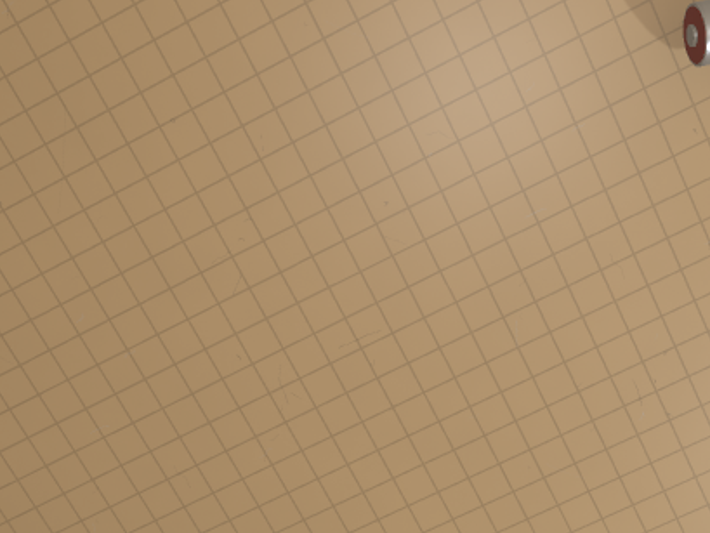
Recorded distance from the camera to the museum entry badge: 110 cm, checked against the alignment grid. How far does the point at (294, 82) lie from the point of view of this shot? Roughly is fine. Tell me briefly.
About 29 cm from the camera.

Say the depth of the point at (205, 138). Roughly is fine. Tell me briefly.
About 30 cm from the camera.

